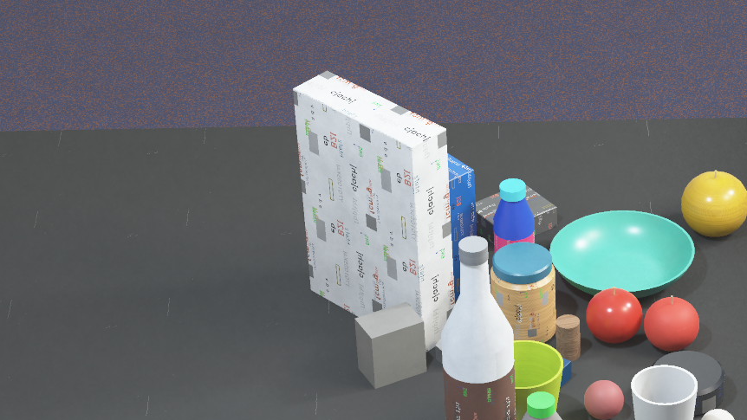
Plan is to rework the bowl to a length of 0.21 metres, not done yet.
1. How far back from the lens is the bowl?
3.2 metres
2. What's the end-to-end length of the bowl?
0.17 metres
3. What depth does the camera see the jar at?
3 metres
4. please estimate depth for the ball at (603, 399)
2.91 metres
